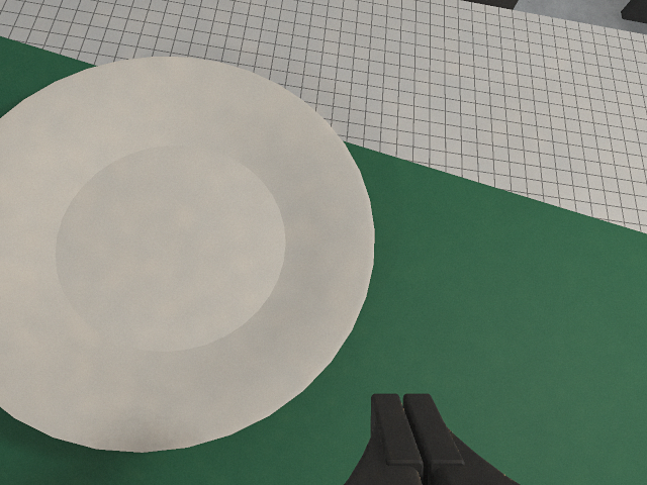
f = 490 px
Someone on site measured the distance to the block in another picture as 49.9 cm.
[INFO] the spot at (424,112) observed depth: 30 cm.
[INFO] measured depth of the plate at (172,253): 24 cm.
